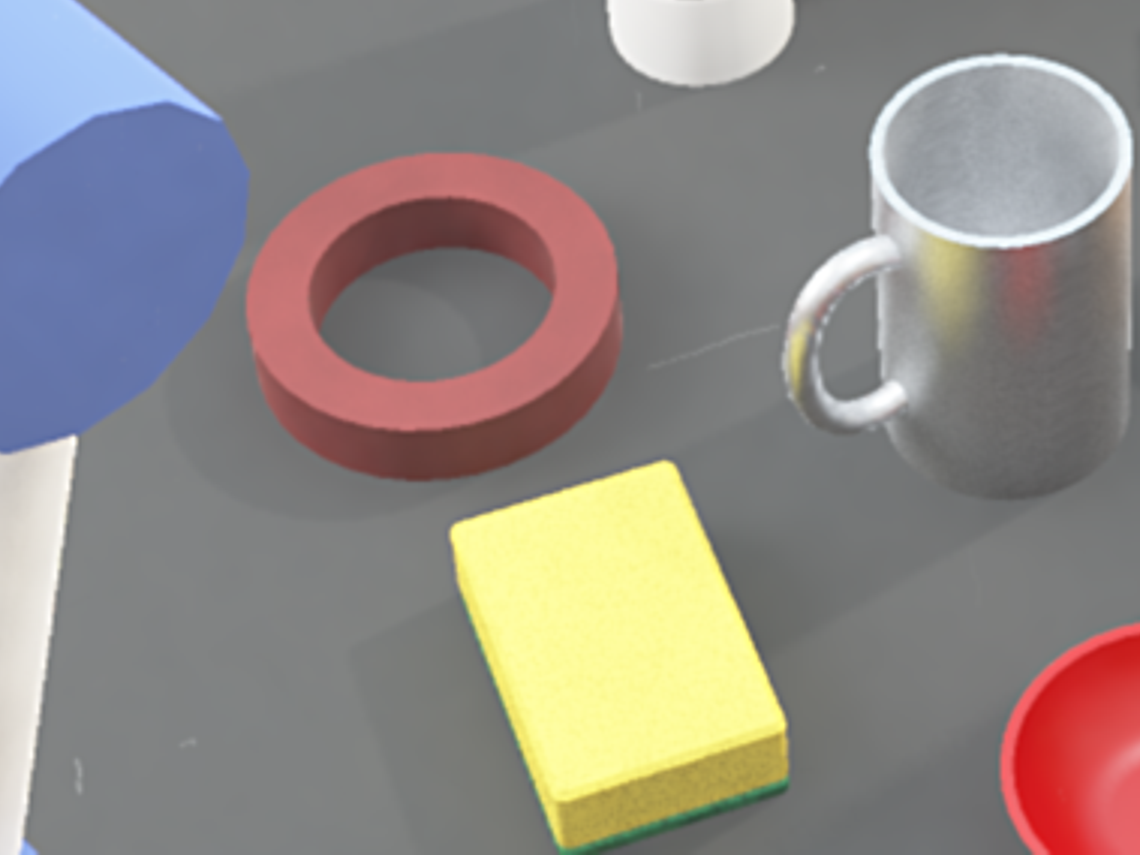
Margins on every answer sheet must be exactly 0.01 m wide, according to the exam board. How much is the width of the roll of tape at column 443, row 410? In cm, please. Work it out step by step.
Depth ~ 142.3 cm
Endpoints: (253, 343), (617, 291)
Size in the image = sqrt((617 - 253)**2 + (343 - 291)**2) = 368 px
Focal length ~ 4670 px
Physical size = depth * size in the image / focal length = 142.3 * 368 / 4670 = 11.2 cm
